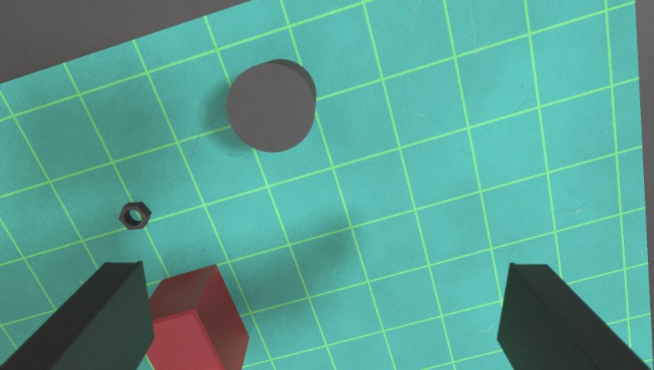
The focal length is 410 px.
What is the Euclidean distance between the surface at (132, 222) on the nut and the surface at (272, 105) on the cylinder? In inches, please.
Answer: roughly 3.4 inches
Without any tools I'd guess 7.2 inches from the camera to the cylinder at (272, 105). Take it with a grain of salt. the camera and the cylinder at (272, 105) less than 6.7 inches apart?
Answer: yep
